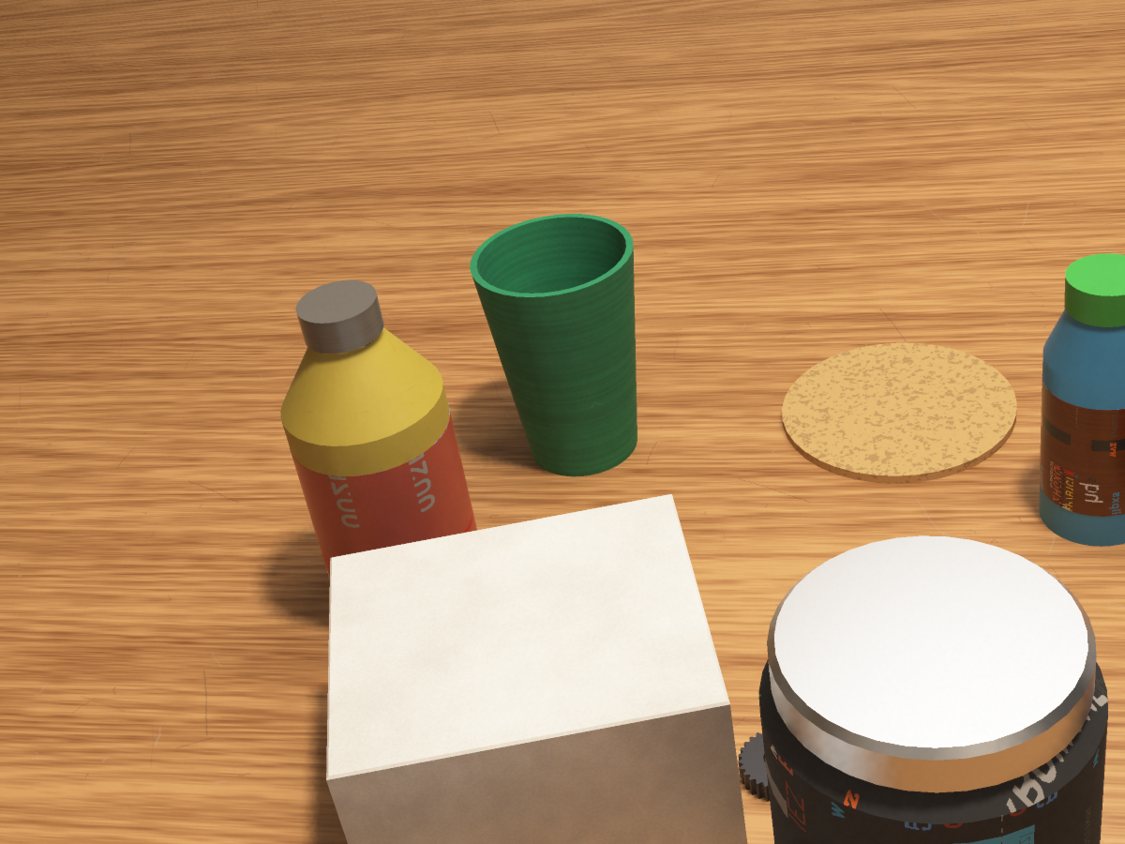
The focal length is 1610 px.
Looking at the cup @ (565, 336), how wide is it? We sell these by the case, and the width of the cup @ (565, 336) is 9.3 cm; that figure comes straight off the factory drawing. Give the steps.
Real size ≈ 9.3 cm (given)
So the width is 9.3 cm.
